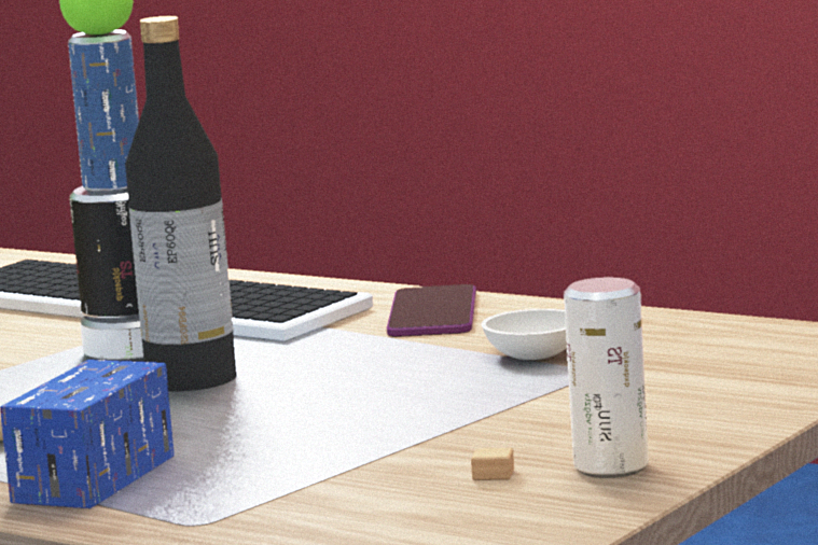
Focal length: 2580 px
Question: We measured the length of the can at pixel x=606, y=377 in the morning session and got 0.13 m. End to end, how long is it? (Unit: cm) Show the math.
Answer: Actual size ≈ 13.0 cm (from the question)
So the length is 13.0 cm.
